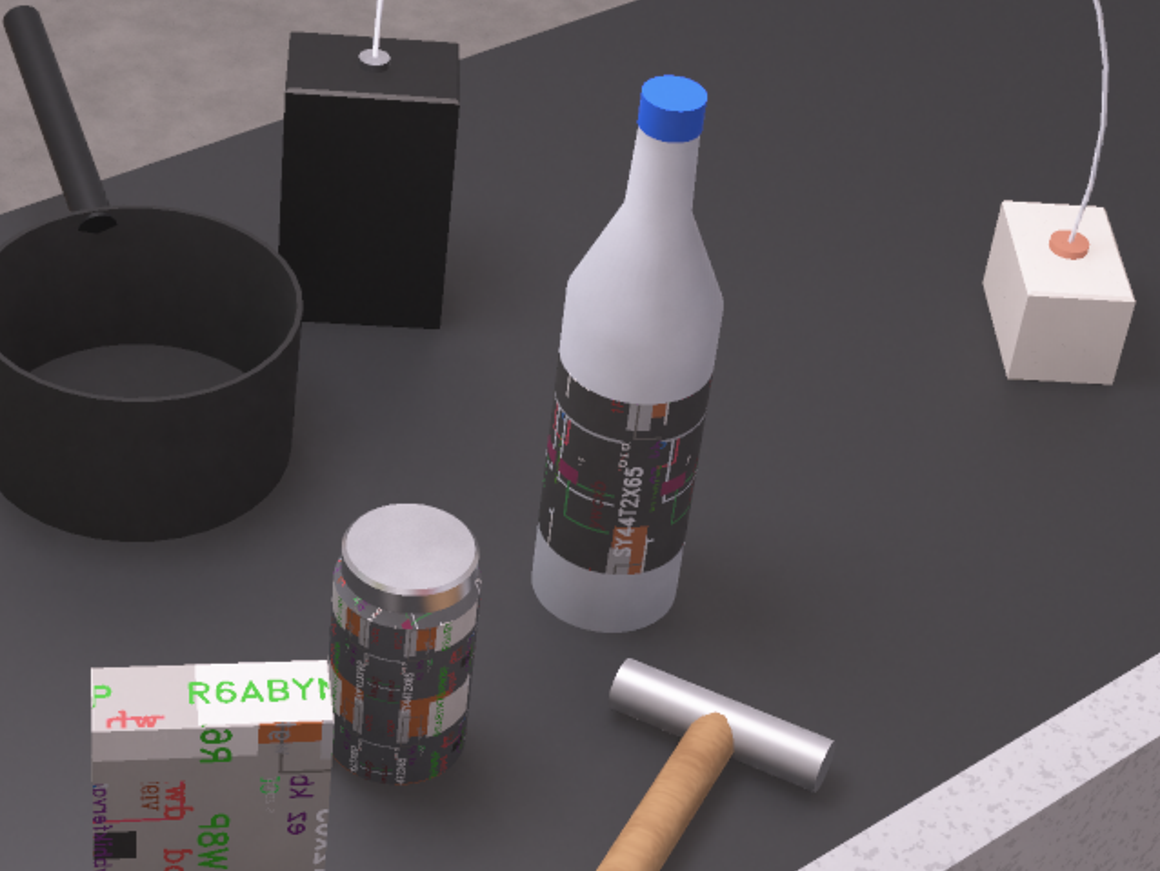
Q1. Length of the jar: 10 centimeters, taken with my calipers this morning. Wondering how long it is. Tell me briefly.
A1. Based on your figure, 10 centimeters.

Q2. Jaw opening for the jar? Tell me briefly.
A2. 5 centimeters

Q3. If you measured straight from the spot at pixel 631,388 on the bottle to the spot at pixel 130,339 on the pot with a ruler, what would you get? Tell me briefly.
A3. I get 27 centimeters.

